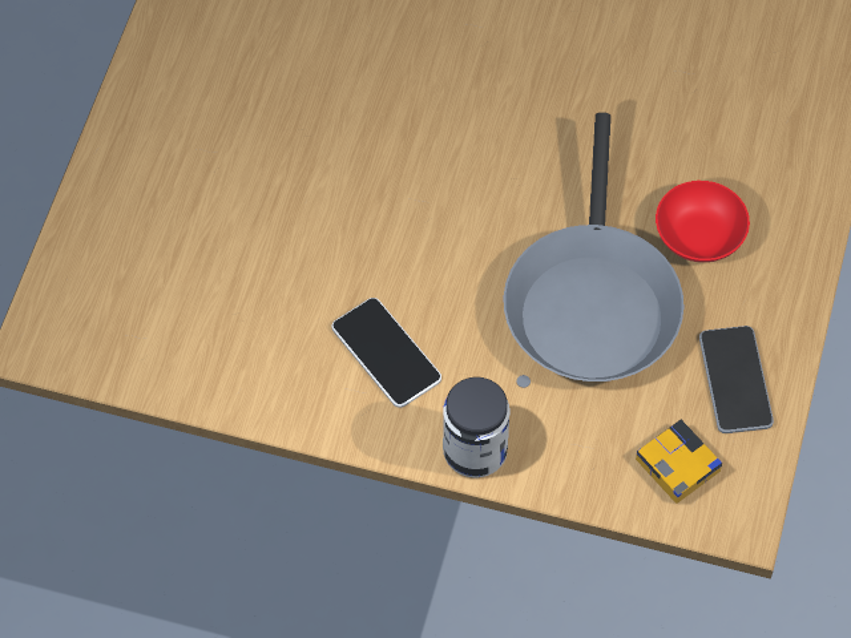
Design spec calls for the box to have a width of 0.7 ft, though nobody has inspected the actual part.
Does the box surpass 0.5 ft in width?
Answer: No.
